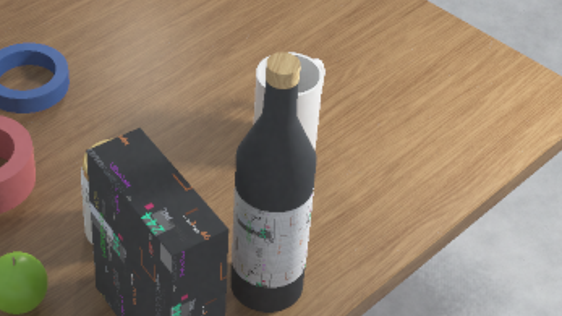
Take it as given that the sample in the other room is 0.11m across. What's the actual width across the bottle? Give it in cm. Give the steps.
Distance ≈ 110.7 cm
Endpoints: (235, 178), (313, 186)
Apparent size = sqrt((313 - 235)^2 + (186 - 178)^2) = 78 px
Focal length ≈ 1180 px
True size = distance * apparent size / focal length = 110.7 * 78 / 1180 = 7.3 cm
